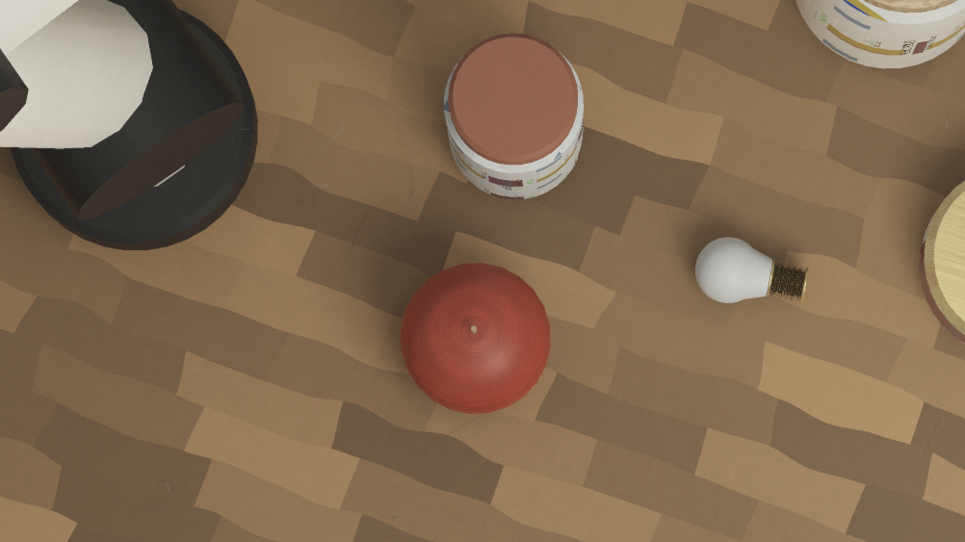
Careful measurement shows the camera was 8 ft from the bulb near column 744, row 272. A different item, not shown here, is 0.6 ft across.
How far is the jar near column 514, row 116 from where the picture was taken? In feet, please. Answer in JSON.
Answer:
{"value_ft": 7.7}
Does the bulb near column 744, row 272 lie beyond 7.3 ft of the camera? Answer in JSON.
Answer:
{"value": true}
